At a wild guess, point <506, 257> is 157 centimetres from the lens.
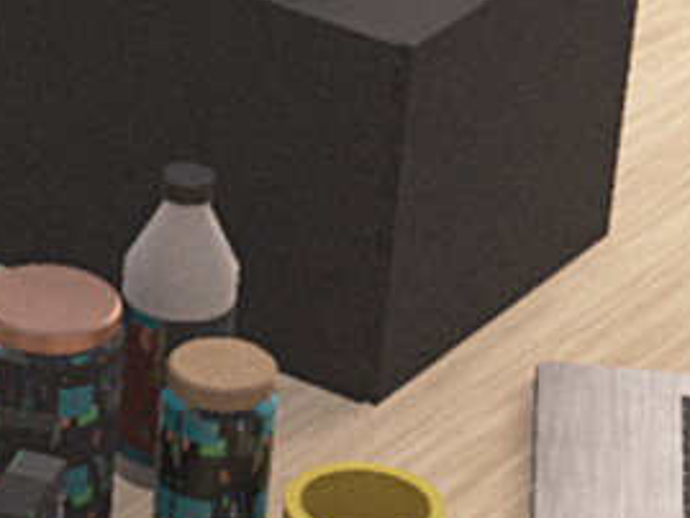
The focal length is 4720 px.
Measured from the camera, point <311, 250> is 286 centimetres away.
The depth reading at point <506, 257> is 298 centimetres.
